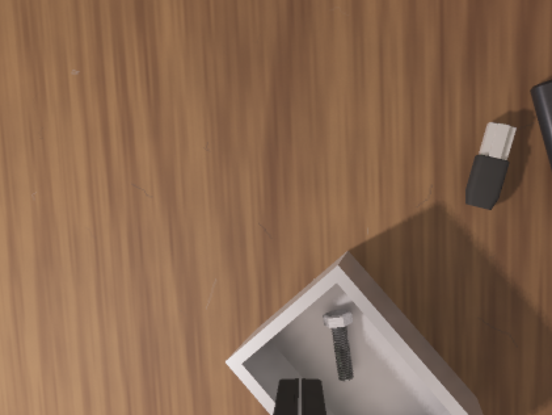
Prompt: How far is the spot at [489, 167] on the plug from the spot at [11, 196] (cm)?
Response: 25.3

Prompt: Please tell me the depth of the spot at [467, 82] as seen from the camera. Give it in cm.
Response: 22.2

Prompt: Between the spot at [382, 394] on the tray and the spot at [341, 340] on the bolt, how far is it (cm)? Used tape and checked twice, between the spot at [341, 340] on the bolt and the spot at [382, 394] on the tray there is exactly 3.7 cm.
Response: 3.7

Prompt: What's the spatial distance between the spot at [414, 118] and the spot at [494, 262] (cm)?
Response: 7.8

